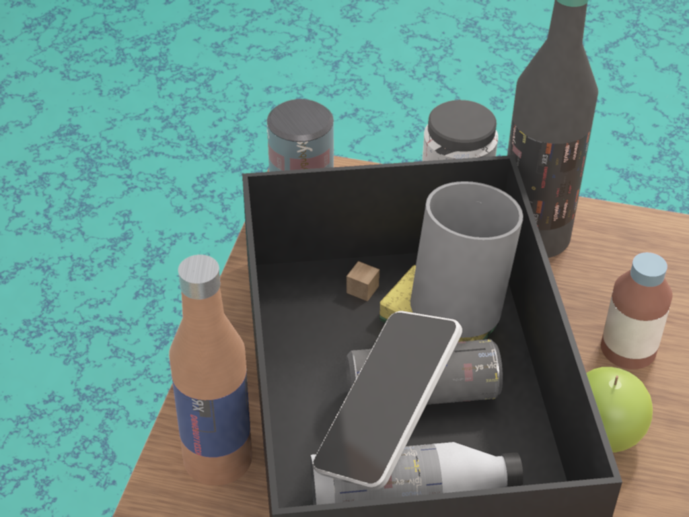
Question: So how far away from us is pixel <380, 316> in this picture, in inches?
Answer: 47 inches

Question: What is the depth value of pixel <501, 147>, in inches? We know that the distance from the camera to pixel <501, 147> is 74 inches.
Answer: 74 inches

